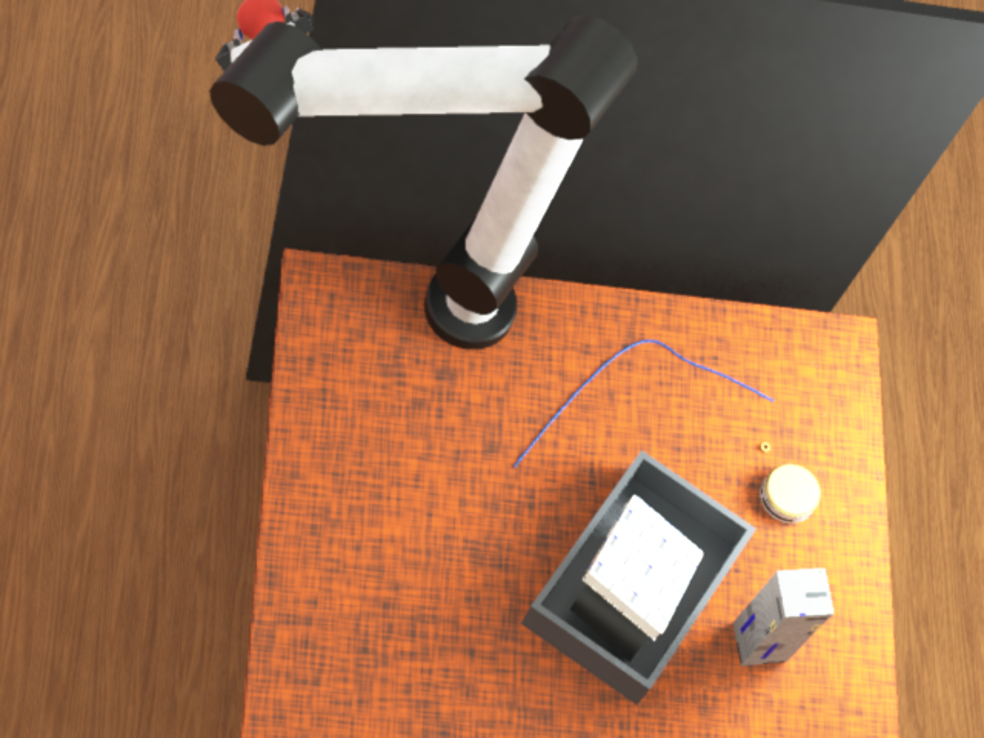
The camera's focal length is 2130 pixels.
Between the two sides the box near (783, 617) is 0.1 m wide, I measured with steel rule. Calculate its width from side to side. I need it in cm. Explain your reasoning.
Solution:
Physical size ~ 10.0 cm, as given
So the width is 10.0 cm.
